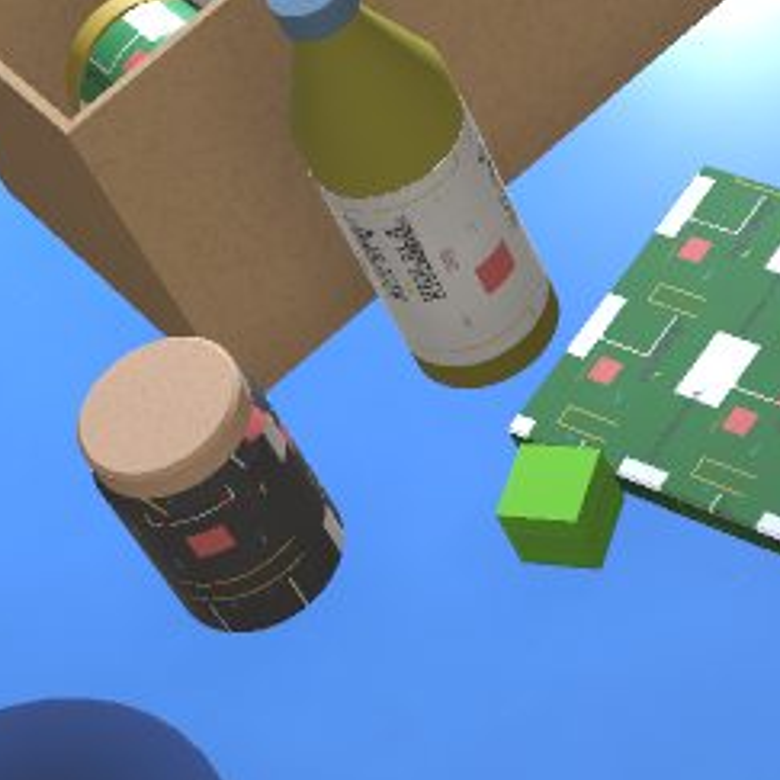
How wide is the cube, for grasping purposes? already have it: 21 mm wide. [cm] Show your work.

Physical size: about 2.1 cm (from the question)
No estimate is needed, so the answer is 2.1 cm.
